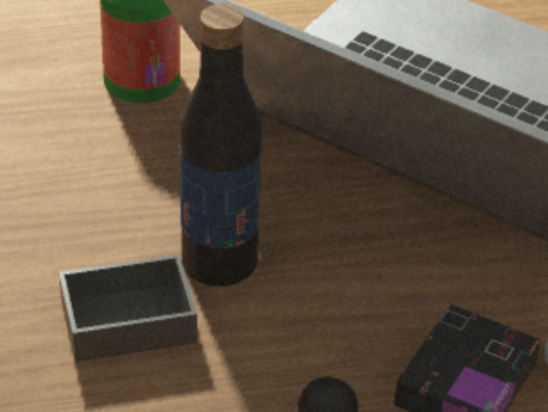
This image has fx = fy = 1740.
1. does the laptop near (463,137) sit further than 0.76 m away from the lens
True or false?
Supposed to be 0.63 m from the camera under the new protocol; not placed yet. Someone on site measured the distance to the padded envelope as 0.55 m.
True.
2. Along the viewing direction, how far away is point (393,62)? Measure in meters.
1.54 m.
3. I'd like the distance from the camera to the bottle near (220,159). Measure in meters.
1.25 m.
